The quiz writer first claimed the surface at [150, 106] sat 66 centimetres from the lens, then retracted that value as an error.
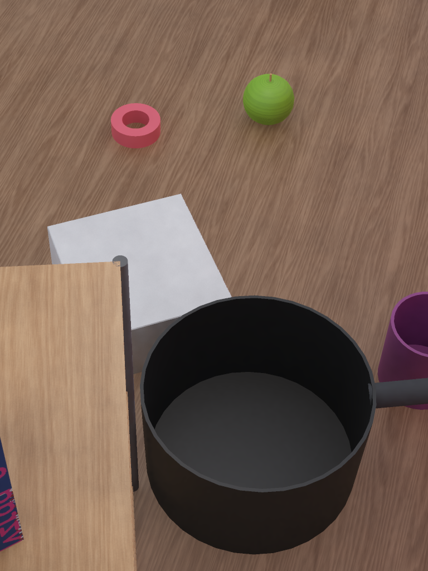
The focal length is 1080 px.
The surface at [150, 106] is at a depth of 128 centimetres.
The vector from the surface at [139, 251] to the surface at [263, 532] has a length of 31.1 centimetres.
